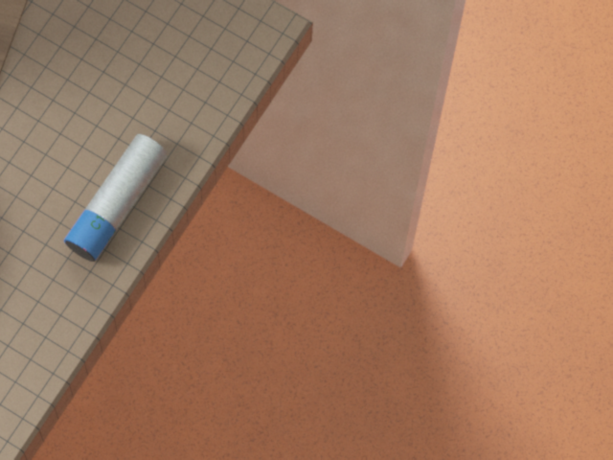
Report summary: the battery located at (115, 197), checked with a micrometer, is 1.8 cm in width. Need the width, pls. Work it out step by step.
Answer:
Physical span ≈ 1.8 cm (from the question)
No estimate is needed, so the answer is 1.8 cm.
